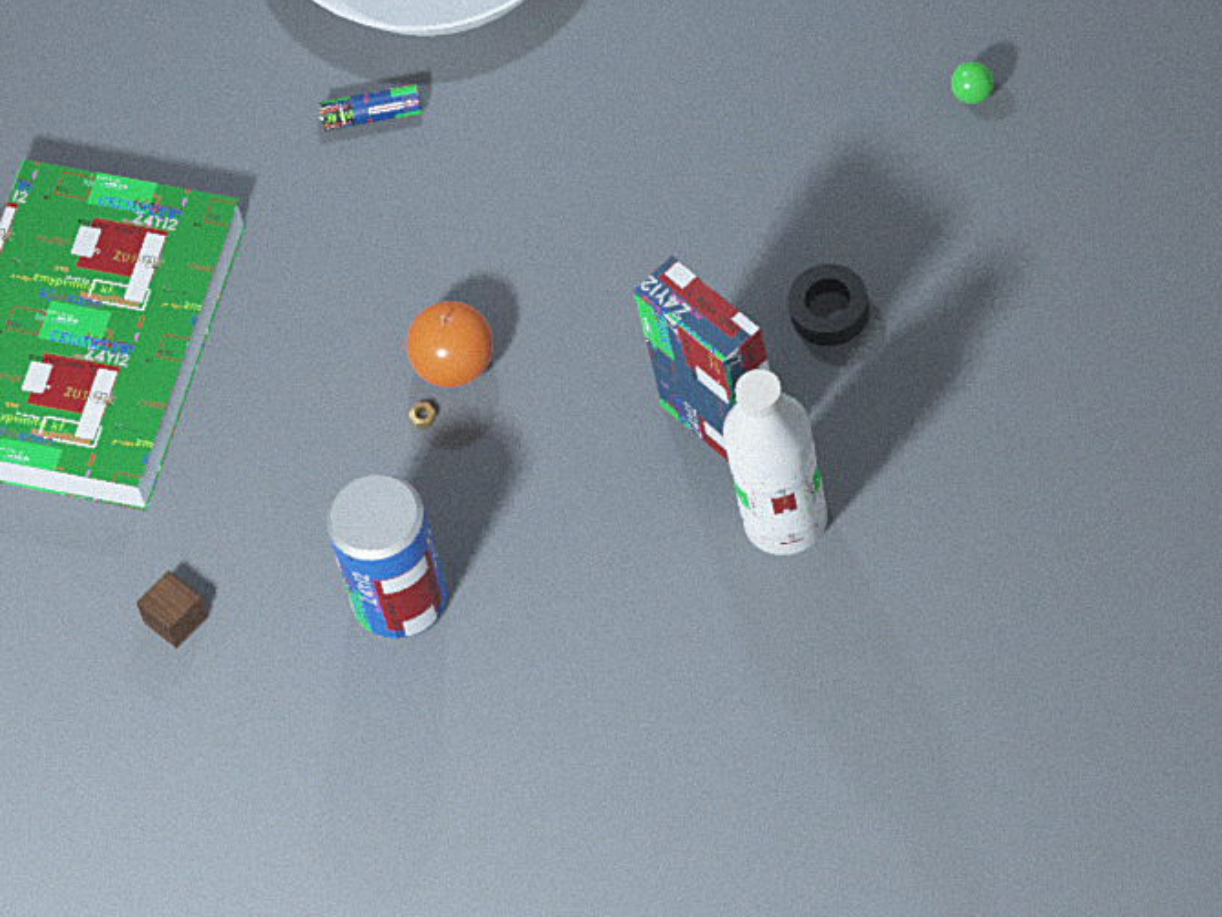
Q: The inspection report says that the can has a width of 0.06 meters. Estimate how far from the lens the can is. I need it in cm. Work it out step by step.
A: Physical size ≈ 6.0 cm (as stated)
Endpoints: (340, 571), (434, 540)
Apparent size = √((434 - 340)² + (571 - 540)²) = 99 px
Focal length ≈ 7640 px
Depth = focal length × physical size / apparent size = 7640 × 6.0 / 99 = 463.0 cm
